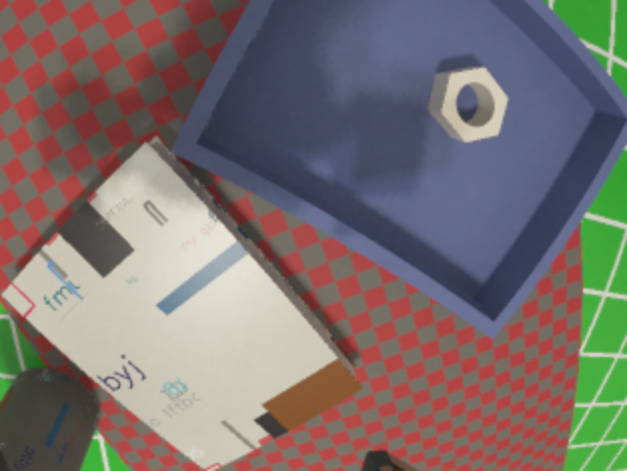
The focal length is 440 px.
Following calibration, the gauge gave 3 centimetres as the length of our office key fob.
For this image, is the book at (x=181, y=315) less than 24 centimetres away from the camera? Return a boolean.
True
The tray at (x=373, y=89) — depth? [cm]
20 centimetres.
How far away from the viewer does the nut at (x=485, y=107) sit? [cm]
20 centimetres.
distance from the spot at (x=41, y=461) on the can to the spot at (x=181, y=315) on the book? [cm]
11 centimetres.
